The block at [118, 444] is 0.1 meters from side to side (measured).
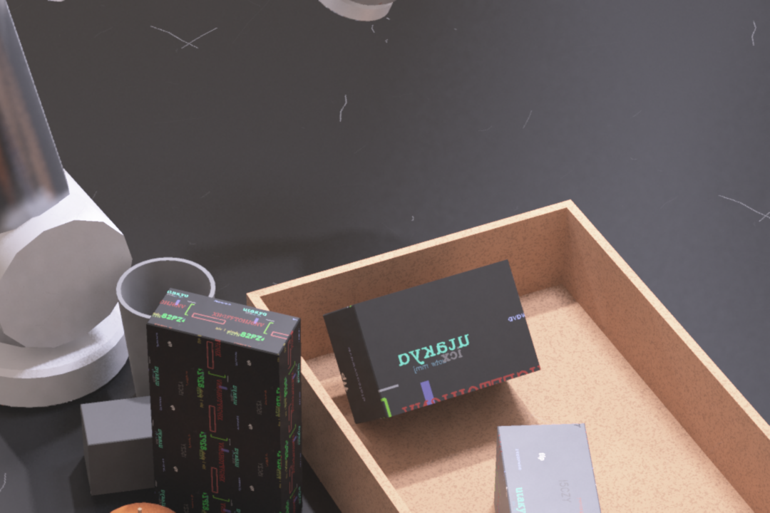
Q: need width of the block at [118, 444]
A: In reality, the block at [118, 444] is 0.1 meters wide.
